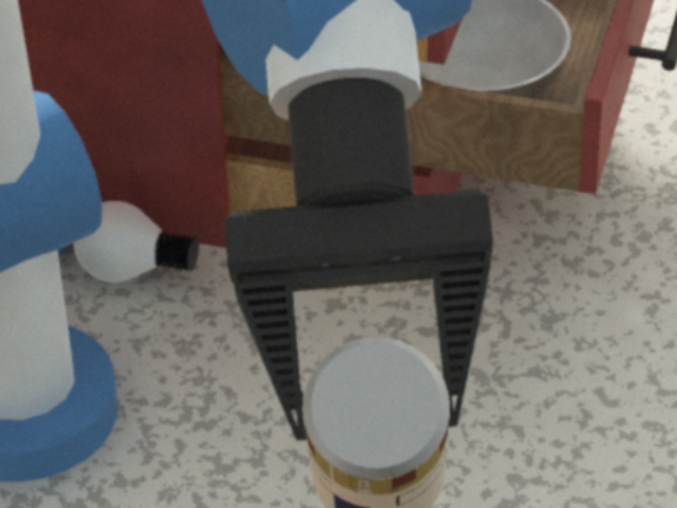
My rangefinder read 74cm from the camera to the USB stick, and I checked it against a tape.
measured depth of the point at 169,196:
174.4cm
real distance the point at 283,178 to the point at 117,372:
18.5cm
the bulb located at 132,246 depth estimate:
170.2cm
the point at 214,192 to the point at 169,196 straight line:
3.6cm
